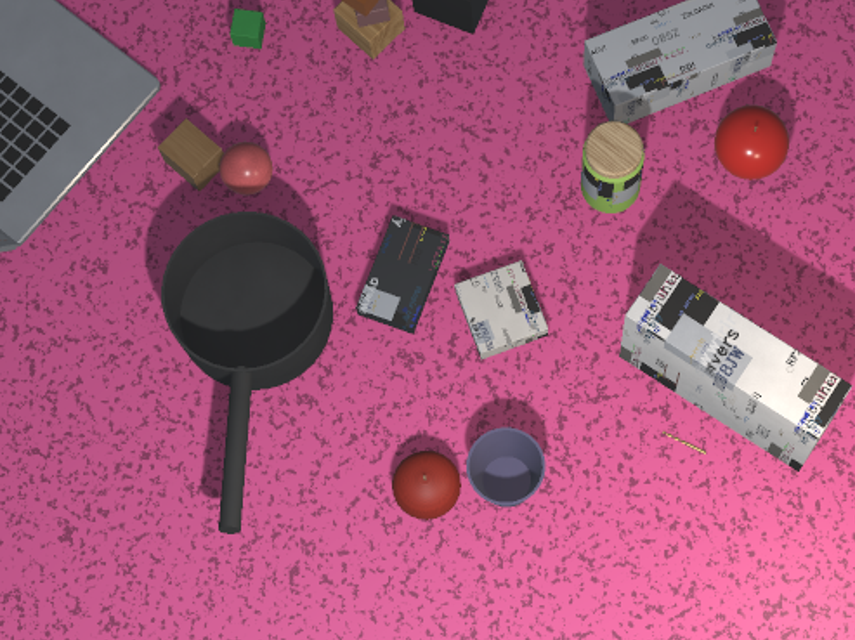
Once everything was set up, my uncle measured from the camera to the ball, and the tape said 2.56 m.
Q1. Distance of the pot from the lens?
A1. 2.57 m

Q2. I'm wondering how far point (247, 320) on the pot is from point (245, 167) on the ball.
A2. 0.18 m

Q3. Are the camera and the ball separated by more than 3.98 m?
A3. Nope

